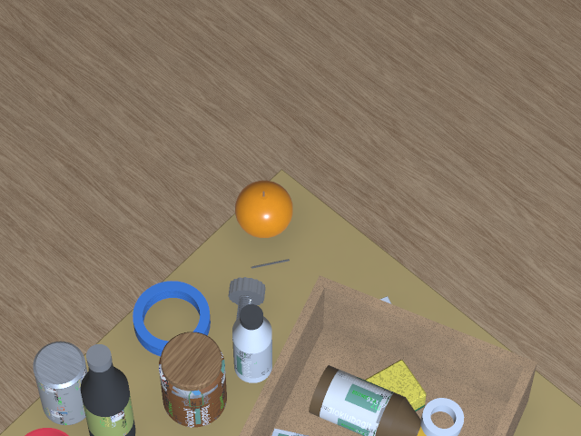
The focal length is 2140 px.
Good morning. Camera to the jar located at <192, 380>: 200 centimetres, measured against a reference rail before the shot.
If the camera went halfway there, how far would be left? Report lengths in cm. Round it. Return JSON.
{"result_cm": 100}
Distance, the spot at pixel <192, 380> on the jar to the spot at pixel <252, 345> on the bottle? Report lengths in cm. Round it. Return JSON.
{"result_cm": 7}
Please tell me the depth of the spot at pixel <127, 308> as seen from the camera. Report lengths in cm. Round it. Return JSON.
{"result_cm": 270}
